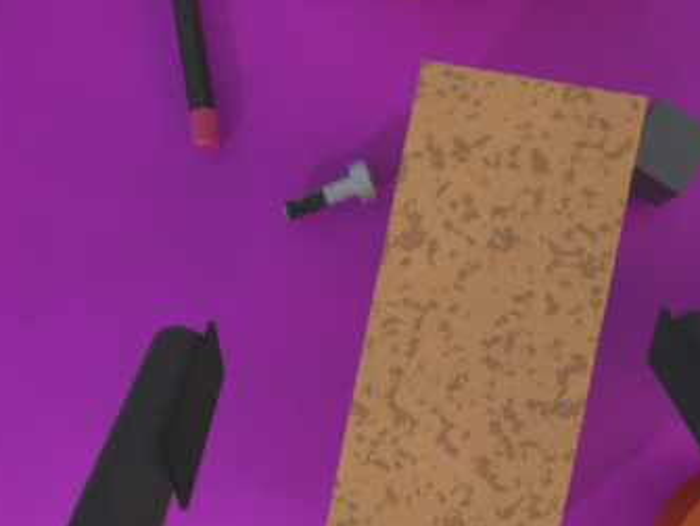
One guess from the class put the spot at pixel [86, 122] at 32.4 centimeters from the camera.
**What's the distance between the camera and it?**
26.3 centimeters

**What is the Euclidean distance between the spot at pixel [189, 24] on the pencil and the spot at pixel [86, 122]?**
5.8 centimeters

